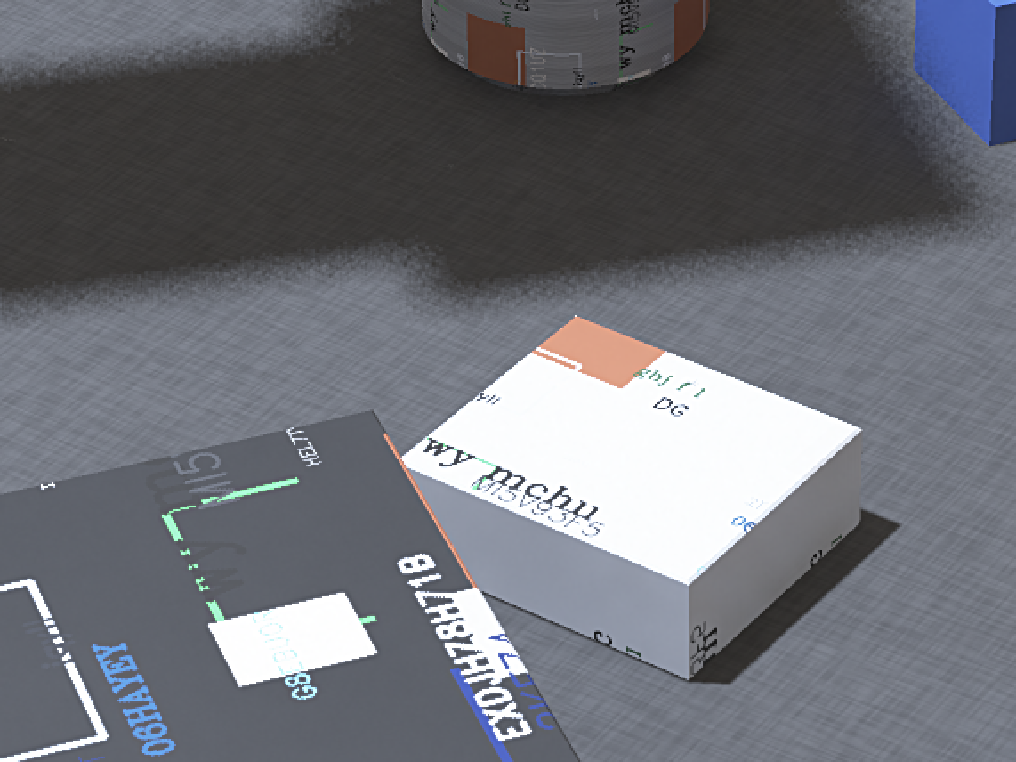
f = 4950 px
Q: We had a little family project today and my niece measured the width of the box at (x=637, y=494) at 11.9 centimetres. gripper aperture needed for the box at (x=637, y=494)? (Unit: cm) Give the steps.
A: Real size ≈ 11.9 cm (given)
No estimate is needed, so the answer is 11.9 cm.
